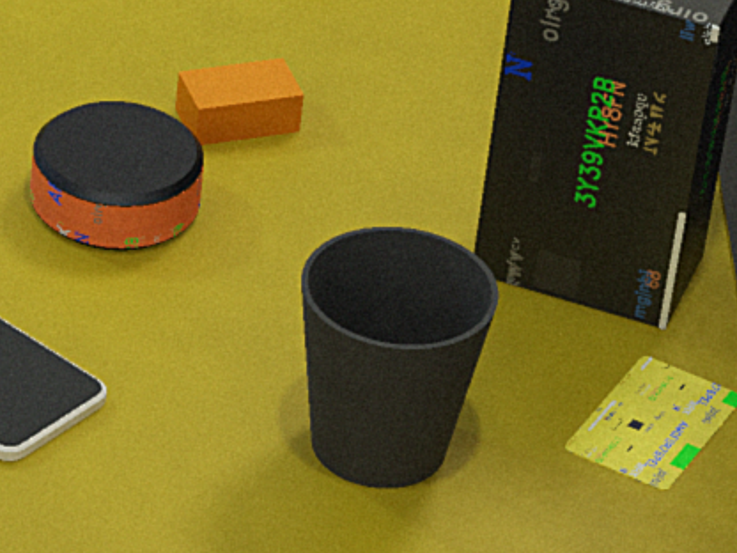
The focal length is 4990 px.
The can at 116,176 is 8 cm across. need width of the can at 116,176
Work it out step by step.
Real span ≈ 8.0 cm, as given
So the width is 8.0 cm.
